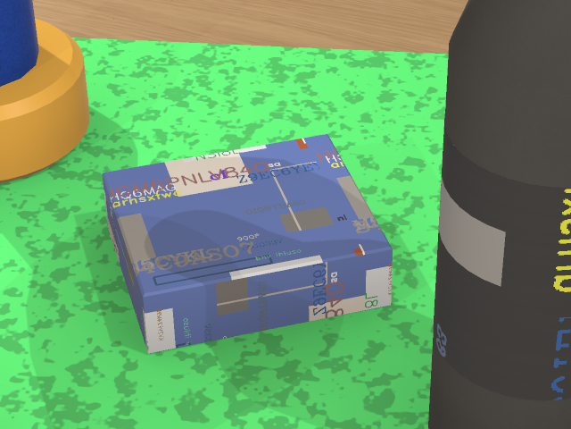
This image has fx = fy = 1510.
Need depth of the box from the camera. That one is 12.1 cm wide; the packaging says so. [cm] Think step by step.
Physical span = 12.1 cm (from the question)
Opposite edges: (120, 264), (372, 214)
Span in the image = √((372 - 120)² + (264 - 214)²) = 257 px
Distance from the camera = focal length · physical span / span in the image = 1510 · 12.1 / 257 = 71.1 cm
